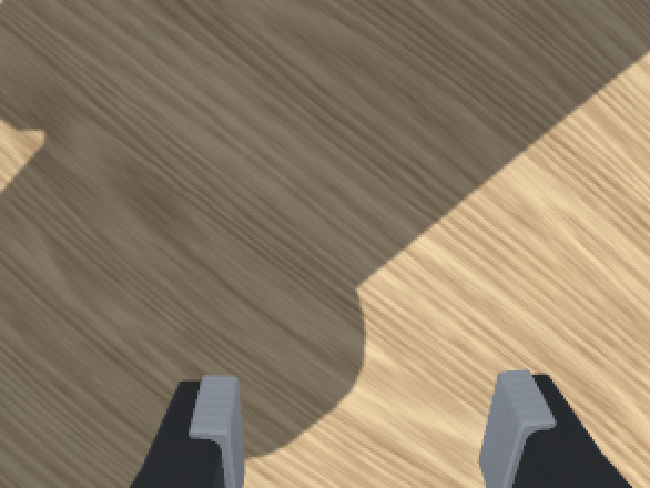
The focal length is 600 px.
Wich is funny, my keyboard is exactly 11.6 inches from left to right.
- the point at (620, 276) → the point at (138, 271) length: 7 inches
